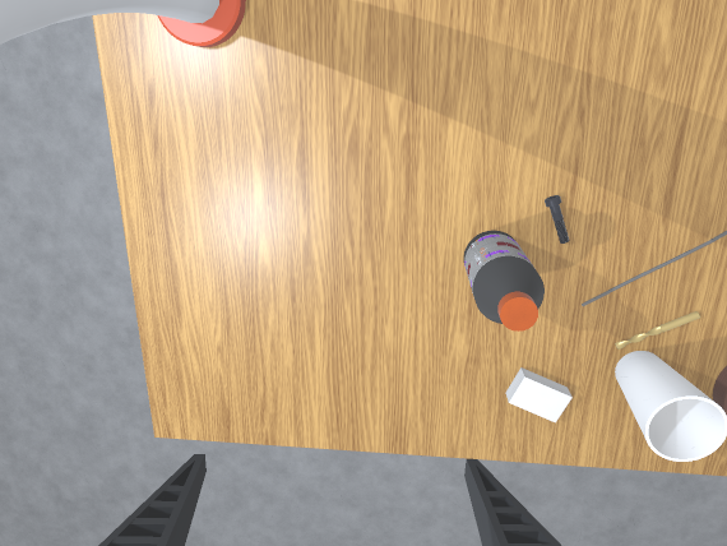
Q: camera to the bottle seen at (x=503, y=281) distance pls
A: 0.47 m
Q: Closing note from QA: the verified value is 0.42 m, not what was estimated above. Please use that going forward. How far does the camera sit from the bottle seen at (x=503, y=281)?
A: 0.42 m
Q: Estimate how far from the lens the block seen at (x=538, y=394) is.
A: 0.555 m
